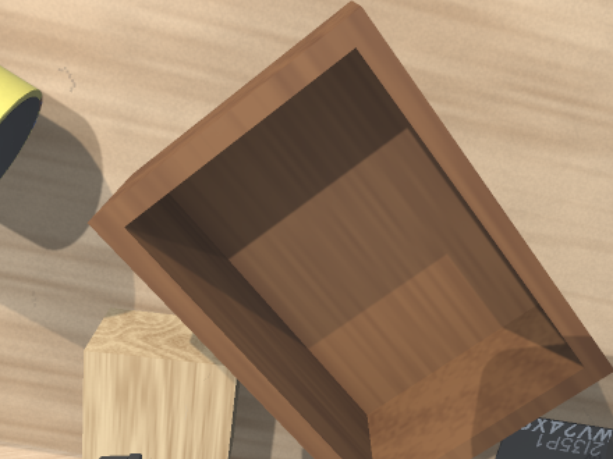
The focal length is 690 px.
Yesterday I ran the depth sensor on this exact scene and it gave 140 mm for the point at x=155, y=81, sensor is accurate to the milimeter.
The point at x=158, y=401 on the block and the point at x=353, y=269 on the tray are 49 mm apart.
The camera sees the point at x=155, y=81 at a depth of 140 mm.
